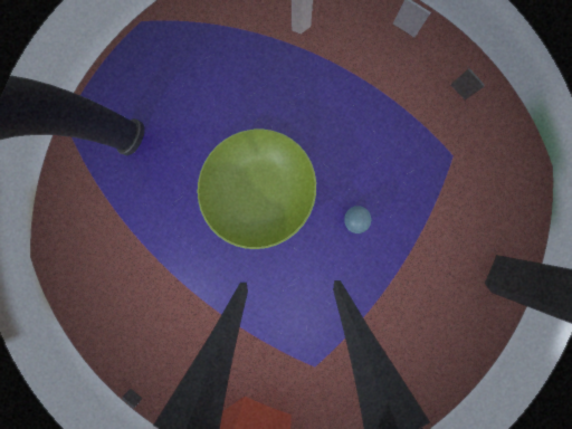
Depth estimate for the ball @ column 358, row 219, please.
About 27.2 centimetres

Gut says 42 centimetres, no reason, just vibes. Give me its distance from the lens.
About 27.2 centimetres

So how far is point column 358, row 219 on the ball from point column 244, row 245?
About 17.2 centimetres

